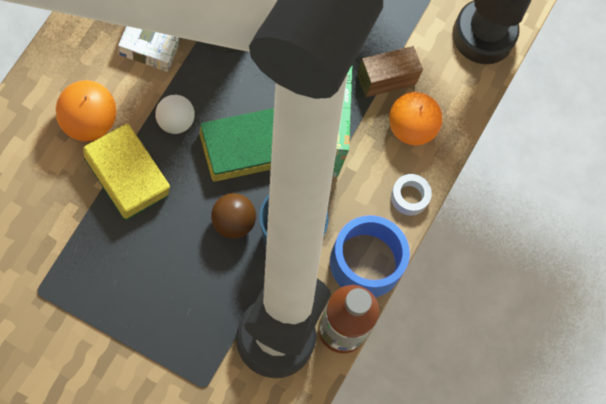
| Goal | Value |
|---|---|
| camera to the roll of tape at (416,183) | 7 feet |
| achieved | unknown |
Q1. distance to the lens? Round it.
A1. roughly 6 feet

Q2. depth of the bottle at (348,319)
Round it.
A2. roughly 6 feet

